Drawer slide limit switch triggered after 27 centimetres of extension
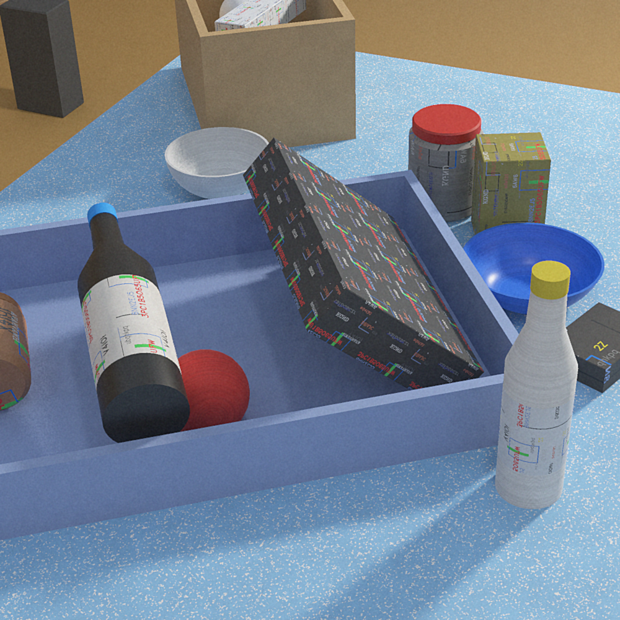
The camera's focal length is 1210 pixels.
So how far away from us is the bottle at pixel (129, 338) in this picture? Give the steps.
Physical size: about 7.4 cm
Edge pixels: (85, 327), (165, 312)
Size in the image = sqrt((165 - 85)^2 + (327 - 312)^2) = 81 px
Distance from the camera = focal length * physical size / size in the image = 1210 * 7.4 / 81 = 110.5 cm
